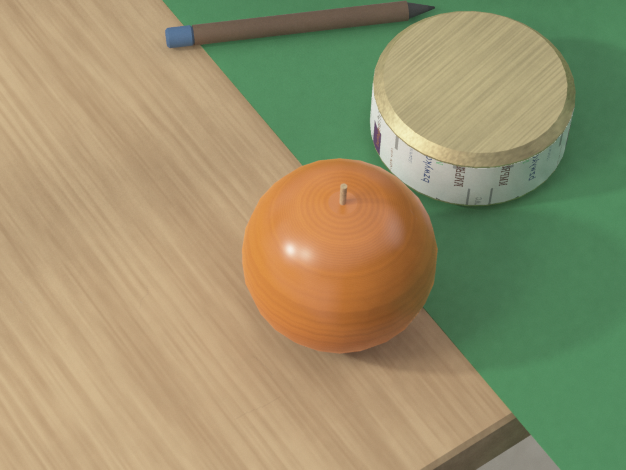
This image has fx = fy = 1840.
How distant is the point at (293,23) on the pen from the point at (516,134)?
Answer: approx. 12.6 cm
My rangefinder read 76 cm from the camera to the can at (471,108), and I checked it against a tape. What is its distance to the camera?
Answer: 76 cm
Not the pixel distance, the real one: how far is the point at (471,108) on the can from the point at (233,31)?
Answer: approx. 12.2 cm
